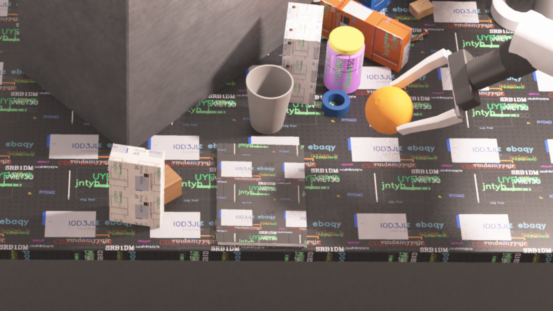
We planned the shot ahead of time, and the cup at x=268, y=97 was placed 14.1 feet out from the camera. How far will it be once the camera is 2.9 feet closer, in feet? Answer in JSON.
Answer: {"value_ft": 11.2}
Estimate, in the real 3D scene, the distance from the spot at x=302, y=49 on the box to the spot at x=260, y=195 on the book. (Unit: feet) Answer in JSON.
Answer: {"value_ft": 1.1}
